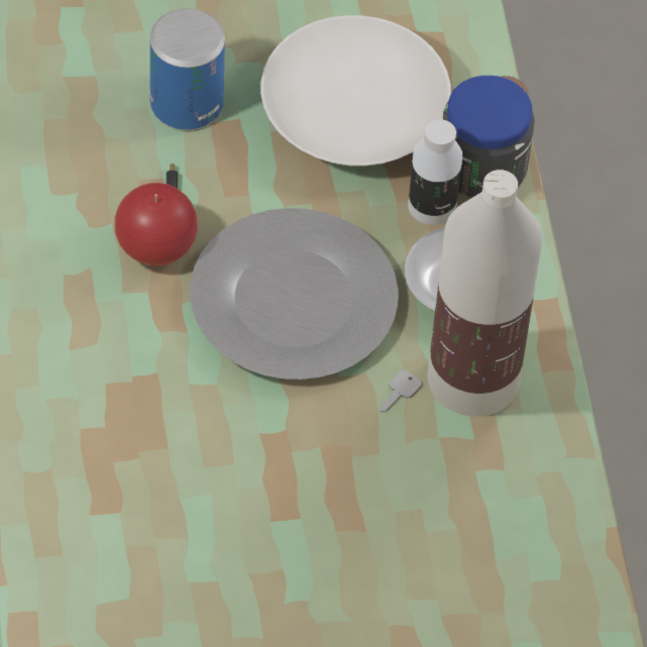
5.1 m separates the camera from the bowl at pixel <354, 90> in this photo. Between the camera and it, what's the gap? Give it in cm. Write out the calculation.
Distance from the camera ≈ 510.0 cm (given)
No estimate is needed, so the answer is 510.0 cm.
